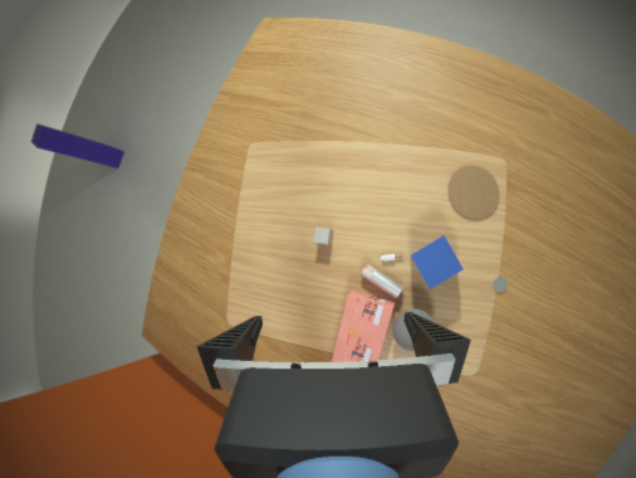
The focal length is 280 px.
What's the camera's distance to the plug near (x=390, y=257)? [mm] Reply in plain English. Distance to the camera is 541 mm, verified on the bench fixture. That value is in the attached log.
That's given as 541 mm.
